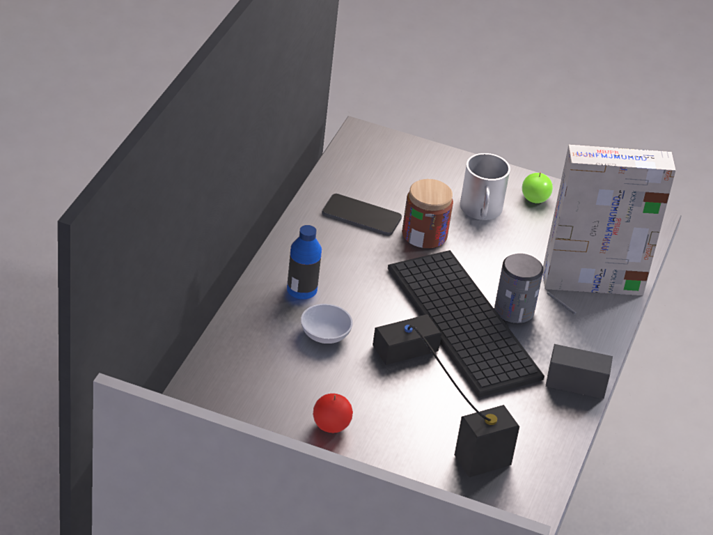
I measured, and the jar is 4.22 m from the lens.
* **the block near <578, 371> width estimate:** 0.13 m.
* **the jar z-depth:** 4.22 m.
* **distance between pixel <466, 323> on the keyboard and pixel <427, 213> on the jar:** 0.29 m.
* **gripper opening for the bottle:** 0.07 m.
